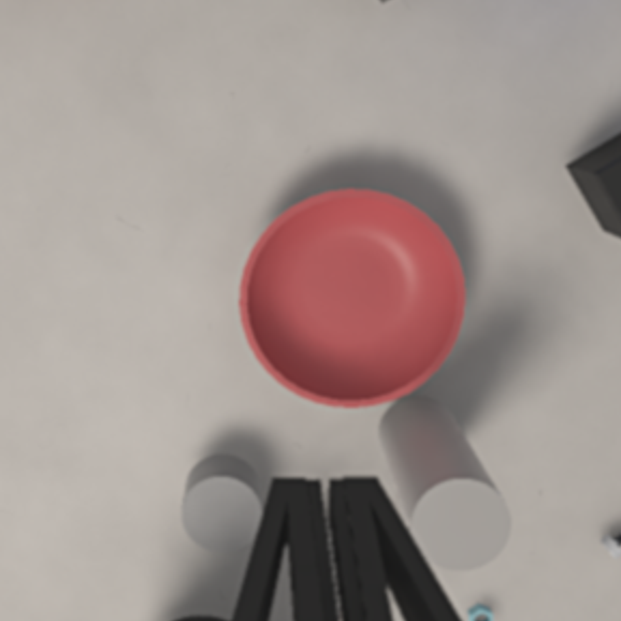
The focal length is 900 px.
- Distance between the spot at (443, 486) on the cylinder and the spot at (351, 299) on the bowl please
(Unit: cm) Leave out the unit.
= 9
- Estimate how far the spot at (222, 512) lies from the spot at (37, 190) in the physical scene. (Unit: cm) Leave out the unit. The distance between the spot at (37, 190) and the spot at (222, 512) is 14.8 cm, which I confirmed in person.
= 14.8
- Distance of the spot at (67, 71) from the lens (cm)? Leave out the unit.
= 33.6
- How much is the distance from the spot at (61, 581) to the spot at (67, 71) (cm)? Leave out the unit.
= 21.7
